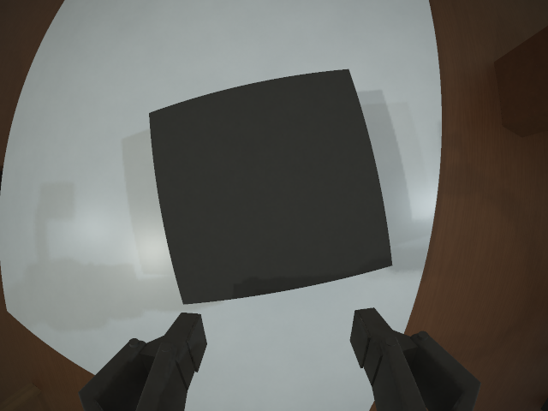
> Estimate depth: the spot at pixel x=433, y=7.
791 millimetres.
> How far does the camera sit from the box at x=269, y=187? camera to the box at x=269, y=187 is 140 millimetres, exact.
140 millimetres.
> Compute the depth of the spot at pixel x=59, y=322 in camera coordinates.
224 millimetres.
